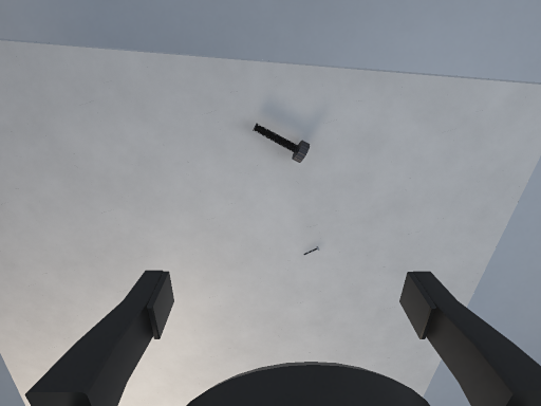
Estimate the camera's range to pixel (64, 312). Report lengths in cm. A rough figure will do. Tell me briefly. That's 55 centimeters.
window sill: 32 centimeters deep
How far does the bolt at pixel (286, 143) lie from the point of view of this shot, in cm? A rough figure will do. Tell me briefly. It's 39 centimeters away.
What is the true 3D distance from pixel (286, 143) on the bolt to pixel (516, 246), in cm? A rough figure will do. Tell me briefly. Around 144 centimeters, point to point.
